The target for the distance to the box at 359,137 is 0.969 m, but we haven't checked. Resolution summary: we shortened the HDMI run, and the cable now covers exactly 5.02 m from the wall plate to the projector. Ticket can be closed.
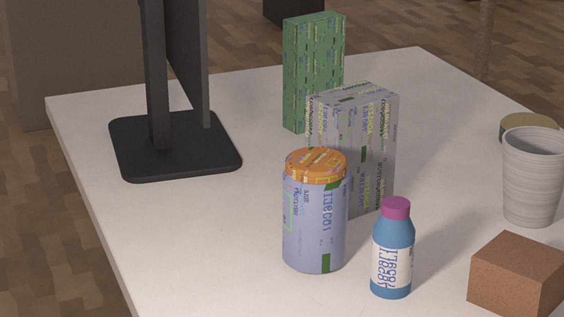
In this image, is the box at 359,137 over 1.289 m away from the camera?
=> nope
